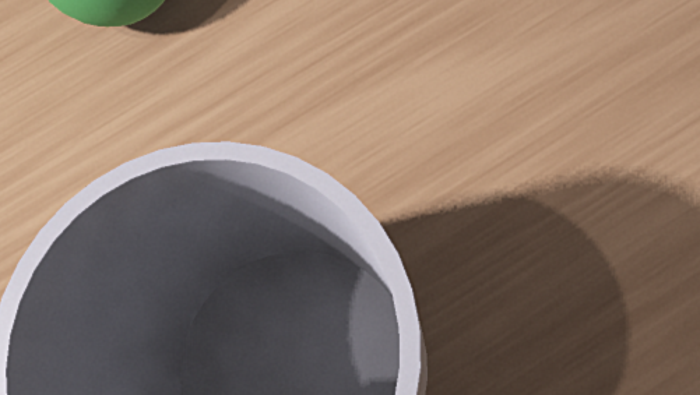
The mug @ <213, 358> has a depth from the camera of 0.186m.
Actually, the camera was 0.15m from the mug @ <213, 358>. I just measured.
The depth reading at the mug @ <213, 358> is 0.15m.
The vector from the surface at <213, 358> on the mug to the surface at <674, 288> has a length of 0.096m.
